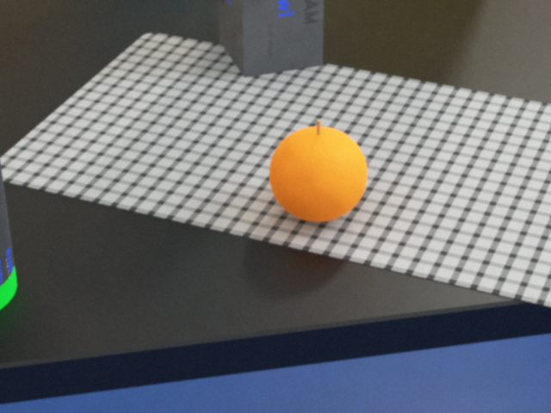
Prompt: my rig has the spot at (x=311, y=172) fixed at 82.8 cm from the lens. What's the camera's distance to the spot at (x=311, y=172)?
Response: 82.8 cm

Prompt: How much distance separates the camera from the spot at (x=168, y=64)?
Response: 105.6 cm

